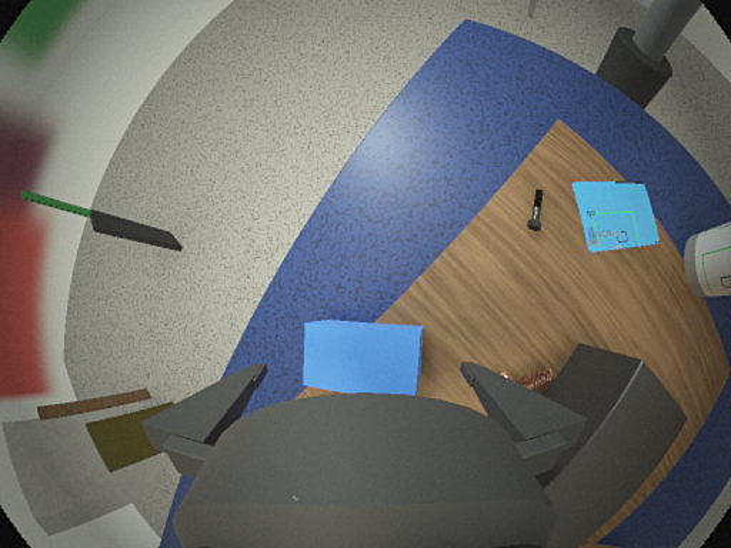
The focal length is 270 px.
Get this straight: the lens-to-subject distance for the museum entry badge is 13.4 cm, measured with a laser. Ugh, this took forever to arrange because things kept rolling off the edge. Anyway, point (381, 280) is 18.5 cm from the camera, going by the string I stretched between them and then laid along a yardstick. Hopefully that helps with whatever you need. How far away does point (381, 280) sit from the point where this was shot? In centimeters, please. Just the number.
18.5
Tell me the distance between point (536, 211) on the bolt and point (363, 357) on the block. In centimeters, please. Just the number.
14.6
